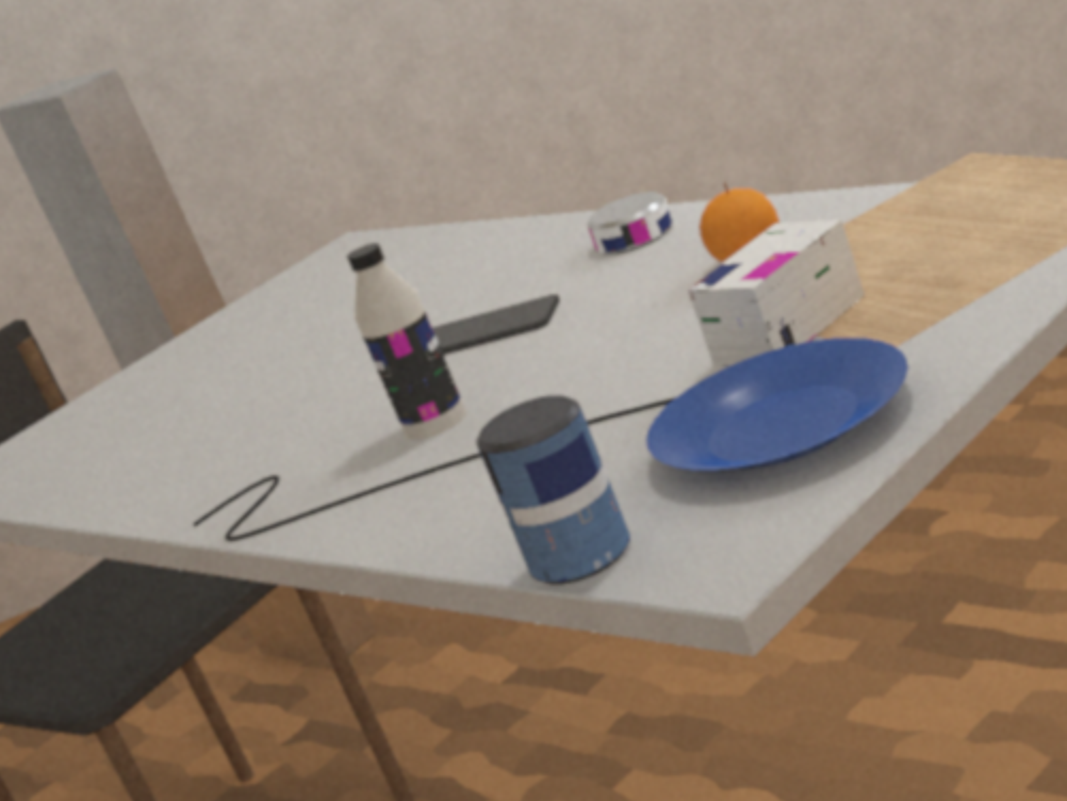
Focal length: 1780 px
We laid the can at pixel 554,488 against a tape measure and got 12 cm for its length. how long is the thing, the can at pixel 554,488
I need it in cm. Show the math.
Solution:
Actual span = 12.0 cm, as given
So the length is 12.0 cm.
